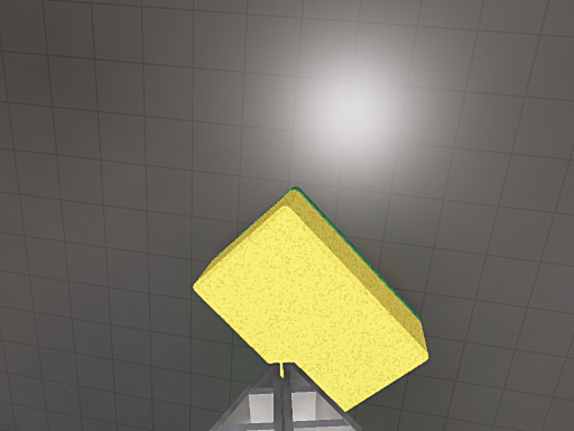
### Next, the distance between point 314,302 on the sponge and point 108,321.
6 inches

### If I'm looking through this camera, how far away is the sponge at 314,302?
8 inches

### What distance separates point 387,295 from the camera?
9 inches

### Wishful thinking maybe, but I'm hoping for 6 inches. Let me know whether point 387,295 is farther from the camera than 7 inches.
Yes

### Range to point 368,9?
8 inches

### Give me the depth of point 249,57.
8 inches

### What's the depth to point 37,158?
10 inches

